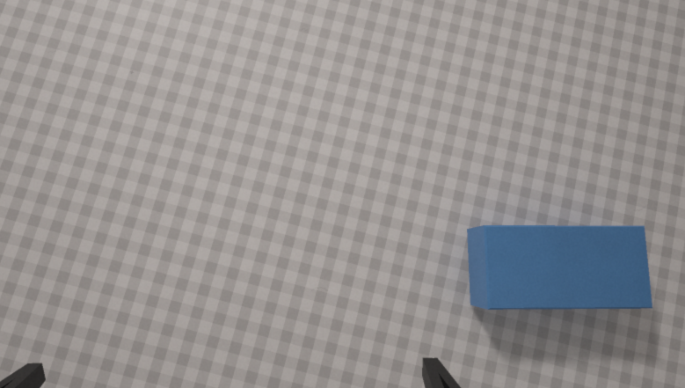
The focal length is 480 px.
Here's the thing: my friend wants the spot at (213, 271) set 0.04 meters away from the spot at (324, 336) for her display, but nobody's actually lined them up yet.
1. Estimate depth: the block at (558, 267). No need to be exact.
About 0.2 meters
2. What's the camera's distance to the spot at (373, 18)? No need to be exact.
About 0.24 meters
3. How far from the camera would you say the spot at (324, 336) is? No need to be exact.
About 0.22 meters
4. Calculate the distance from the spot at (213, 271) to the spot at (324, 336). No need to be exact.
About 0.06 meters
